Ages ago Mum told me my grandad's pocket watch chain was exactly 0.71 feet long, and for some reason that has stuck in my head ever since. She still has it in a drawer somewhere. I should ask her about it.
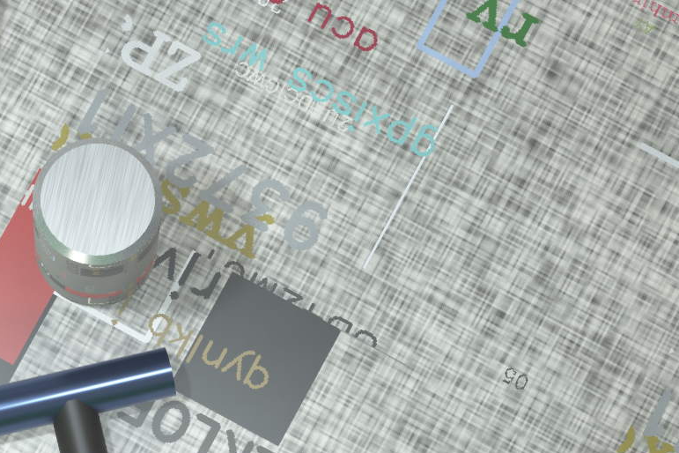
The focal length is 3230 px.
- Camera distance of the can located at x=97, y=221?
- About 5.3 feet
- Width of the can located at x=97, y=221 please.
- About 0.2 feet
